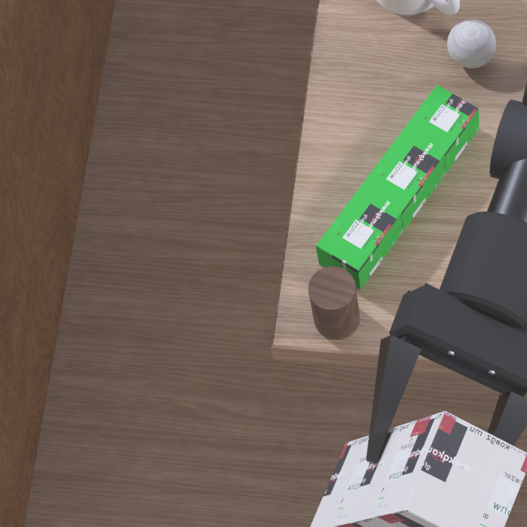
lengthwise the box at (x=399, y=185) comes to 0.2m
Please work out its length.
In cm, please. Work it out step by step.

Physical size = 20.0 cm (as stated)
So the length is 20.0 cm.
